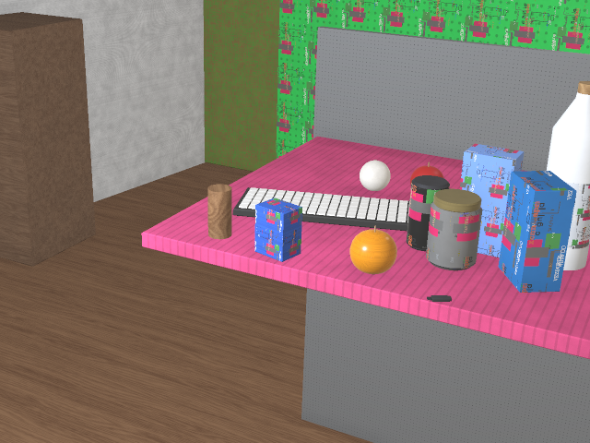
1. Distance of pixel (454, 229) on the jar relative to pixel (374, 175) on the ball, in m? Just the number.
0.38
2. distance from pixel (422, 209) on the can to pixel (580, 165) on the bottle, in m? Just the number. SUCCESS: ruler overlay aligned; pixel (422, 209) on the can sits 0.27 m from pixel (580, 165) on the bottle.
0.27
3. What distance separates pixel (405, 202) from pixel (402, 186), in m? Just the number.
0.15
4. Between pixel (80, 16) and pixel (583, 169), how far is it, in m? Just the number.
2.96
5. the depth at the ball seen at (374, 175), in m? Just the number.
1.74
